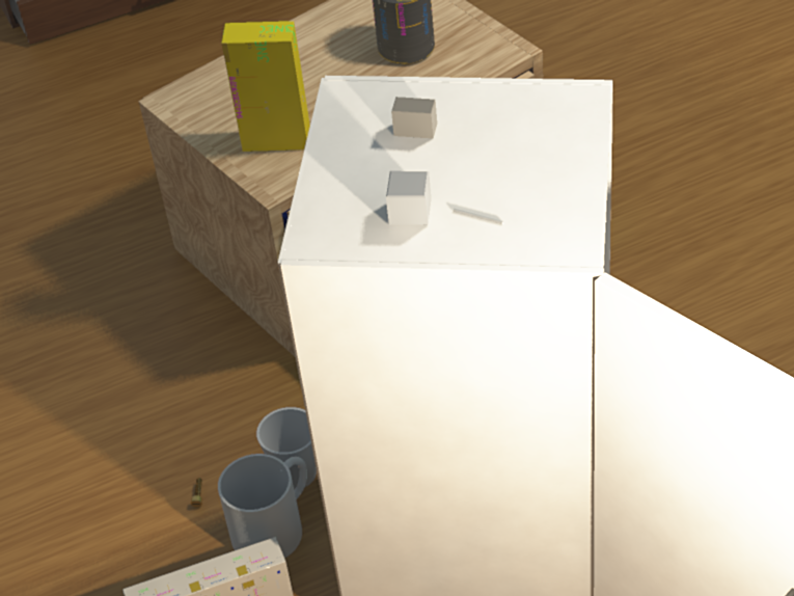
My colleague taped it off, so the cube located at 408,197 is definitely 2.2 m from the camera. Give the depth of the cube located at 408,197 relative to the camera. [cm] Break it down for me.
Distance ~ 220.0 cm, as given
So the depth is 220.0 cm.
